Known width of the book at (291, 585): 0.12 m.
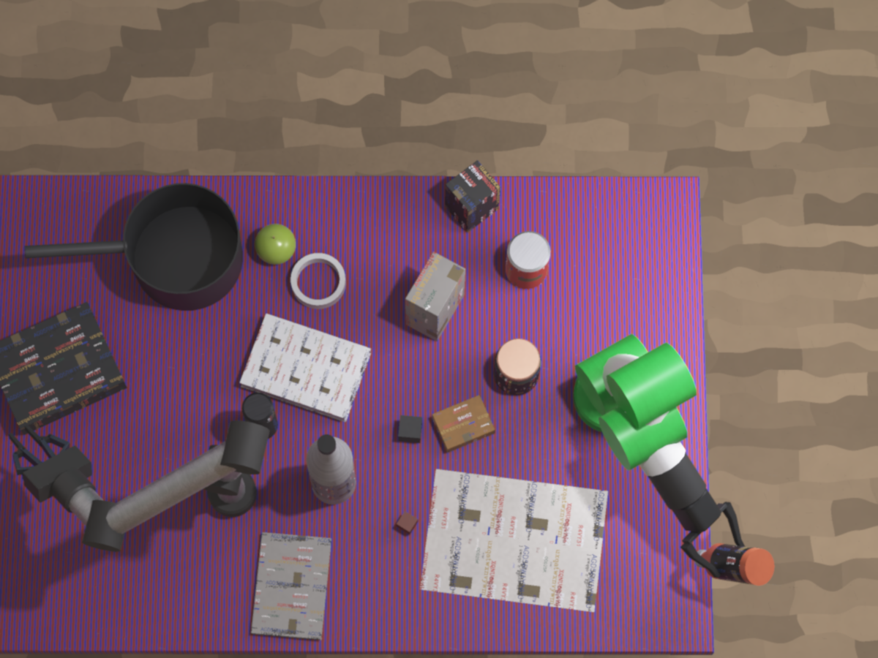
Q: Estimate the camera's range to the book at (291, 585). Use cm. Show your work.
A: True span = 12.0 cm (from the question)
Endpoints: (257, 582), (326, 589)
Apparent span = √((326 - 257)² + (589 - 582)²) = 69 px
Focal length ≈ 2340 px
Distance = focal length · true span / apparent span = 2340 · 12.0 / 69 = 407.0 cm
